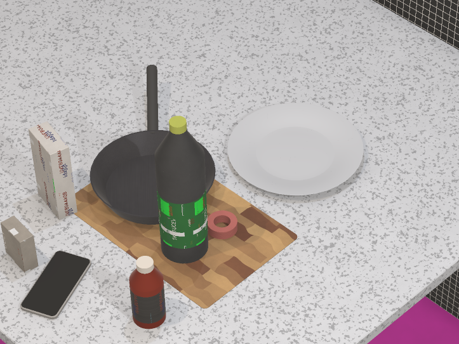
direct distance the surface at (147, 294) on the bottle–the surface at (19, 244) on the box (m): 0.27
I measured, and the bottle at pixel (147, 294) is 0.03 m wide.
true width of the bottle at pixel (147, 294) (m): 0.03
